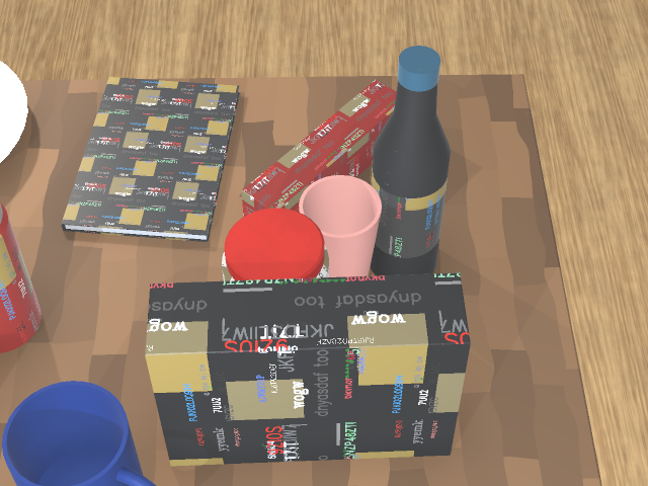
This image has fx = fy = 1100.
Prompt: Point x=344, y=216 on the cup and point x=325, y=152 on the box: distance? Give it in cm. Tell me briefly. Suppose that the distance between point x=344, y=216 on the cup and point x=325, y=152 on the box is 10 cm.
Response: It comes to 10cm.

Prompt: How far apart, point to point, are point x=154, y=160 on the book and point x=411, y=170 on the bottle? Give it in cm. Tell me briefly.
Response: I get 33.2cm.

